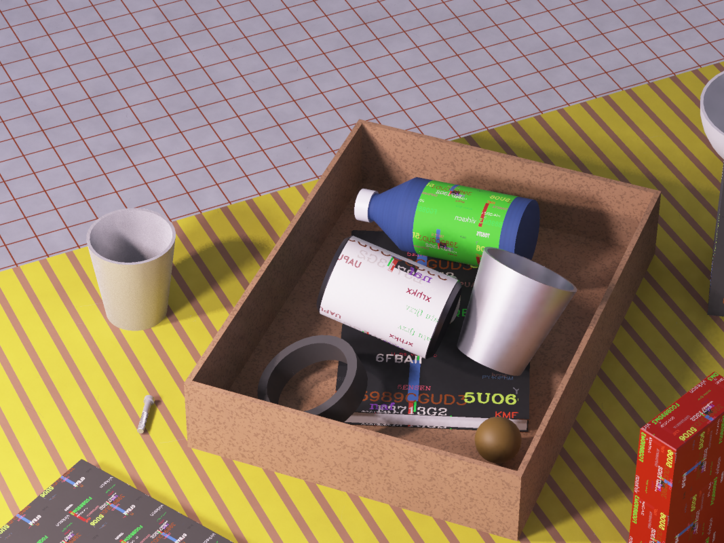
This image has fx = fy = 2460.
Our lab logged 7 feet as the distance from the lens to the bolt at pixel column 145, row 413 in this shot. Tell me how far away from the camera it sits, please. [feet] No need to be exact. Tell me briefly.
You said it's 7 feet.
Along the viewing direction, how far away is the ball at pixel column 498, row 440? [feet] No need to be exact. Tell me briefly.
The depth is 7 feet.
